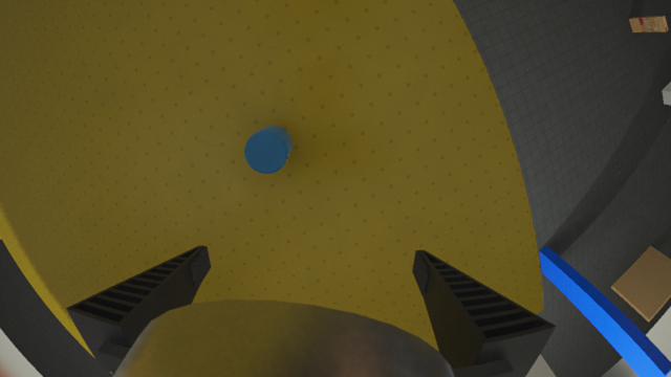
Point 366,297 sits 24cm from the camera.
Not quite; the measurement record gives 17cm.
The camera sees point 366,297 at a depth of 17cm.
